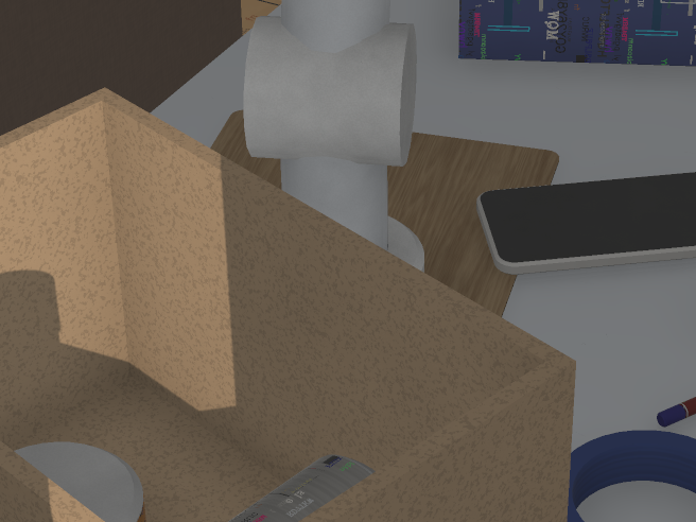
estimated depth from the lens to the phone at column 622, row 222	120 cm
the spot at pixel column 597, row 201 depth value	122 cm
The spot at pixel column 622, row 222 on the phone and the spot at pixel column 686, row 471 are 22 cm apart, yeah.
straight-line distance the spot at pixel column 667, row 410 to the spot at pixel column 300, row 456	20 cm
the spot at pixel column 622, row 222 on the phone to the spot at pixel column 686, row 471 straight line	22 cm
